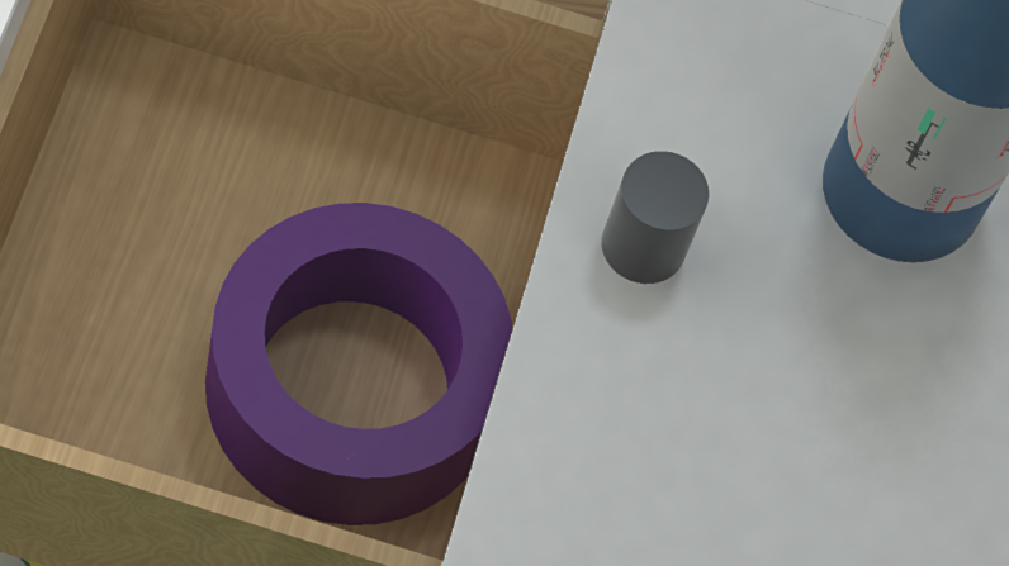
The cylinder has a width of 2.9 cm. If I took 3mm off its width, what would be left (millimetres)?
26
